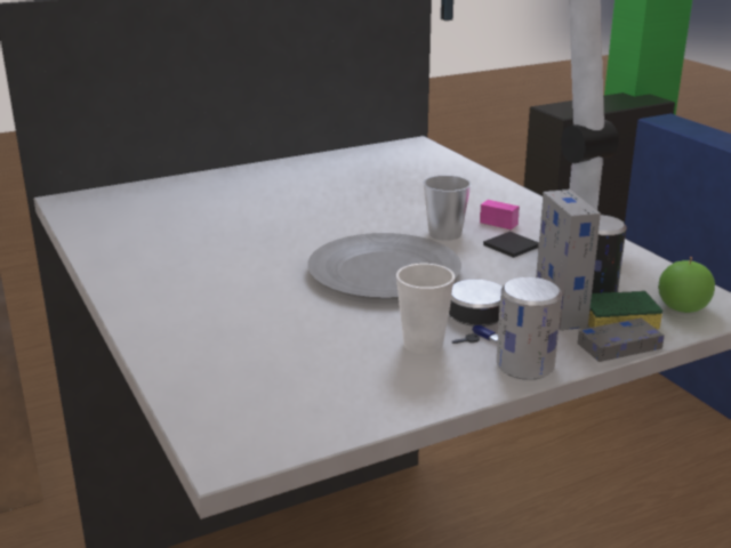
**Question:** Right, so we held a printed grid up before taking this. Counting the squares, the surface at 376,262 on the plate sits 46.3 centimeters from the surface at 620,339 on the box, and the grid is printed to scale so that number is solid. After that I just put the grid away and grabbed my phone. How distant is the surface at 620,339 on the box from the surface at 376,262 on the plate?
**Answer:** 46.3 centimeters.

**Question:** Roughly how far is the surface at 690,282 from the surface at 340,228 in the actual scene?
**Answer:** Approx. 65.1 centimeters.

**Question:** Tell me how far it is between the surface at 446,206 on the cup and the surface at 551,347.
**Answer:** Approx. 48 centimeters.

